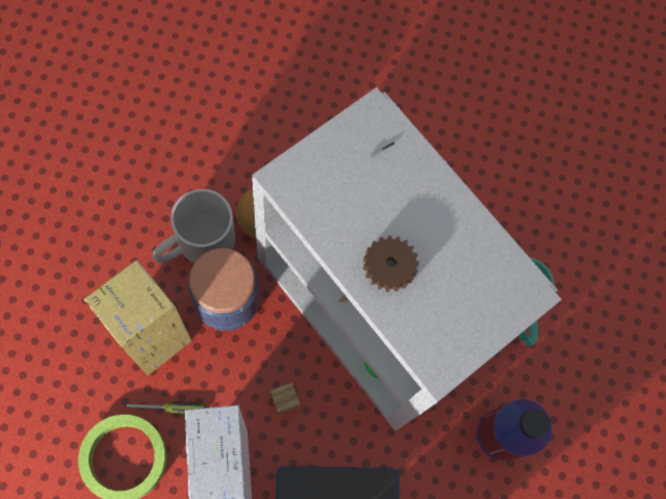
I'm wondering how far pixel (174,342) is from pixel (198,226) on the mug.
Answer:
Around 0.171 metres.
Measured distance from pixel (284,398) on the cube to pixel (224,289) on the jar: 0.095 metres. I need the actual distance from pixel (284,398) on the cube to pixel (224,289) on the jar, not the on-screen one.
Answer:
0.095 metres
